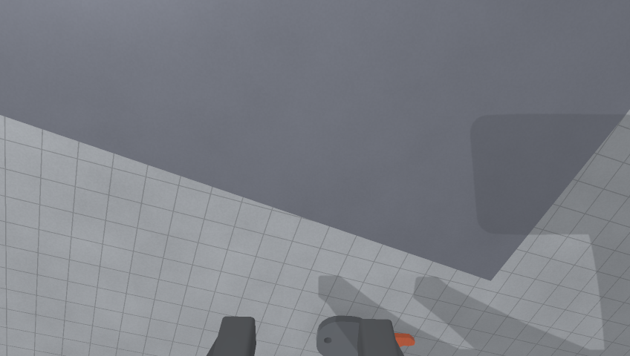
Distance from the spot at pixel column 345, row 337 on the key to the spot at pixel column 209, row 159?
That's roughly 10.9 cm.
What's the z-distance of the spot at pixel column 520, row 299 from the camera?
About 19.7 cm from the camera.
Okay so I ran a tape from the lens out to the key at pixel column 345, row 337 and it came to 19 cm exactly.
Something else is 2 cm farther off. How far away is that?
Going by the figure you gave, it's 21 cm.
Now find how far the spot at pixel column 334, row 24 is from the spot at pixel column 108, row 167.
It comes to 9.4 cm.
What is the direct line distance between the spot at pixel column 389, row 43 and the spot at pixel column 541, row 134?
Straight line: 6.5 cm.
